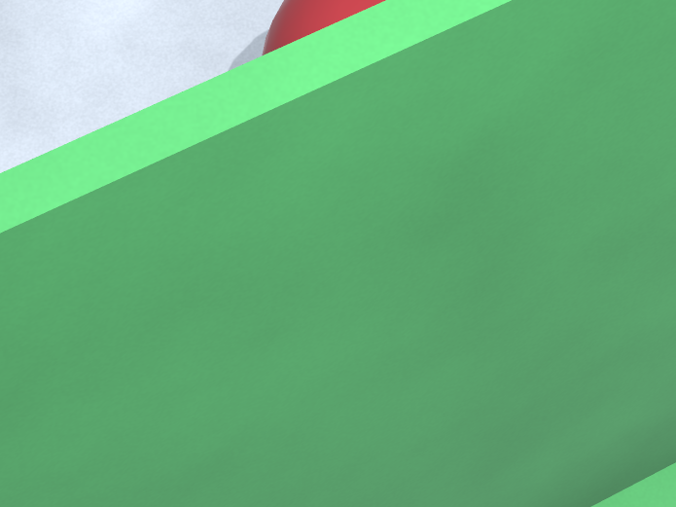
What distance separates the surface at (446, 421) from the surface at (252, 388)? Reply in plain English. Looks like 6.4 cm.
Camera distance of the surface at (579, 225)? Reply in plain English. Close to 36.6 cm.
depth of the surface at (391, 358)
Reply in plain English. I'd say 37.2 cm.
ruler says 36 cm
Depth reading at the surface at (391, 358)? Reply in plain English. The camera is 36 cm from the surface at (391, 358).
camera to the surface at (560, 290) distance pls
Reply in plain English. 37.2 cm from the camera.
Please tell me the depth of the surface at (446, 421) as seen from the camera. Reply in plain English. The depth is 39.5 cm.
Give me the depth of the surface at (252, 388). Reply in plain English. 34.3 cm from the camera.
